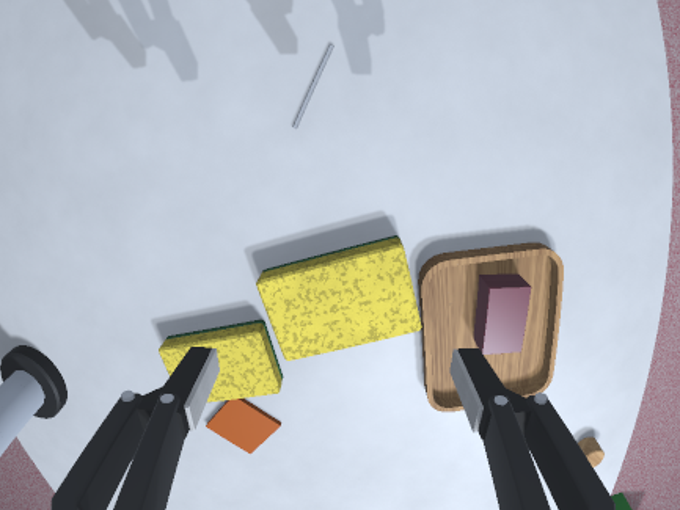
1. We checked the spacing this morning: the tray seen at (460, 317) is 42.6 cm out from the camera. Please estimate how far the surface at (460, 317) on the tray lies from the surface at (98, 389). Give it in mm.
463 mm.
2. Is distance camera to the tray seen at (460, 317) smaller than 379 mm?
No.
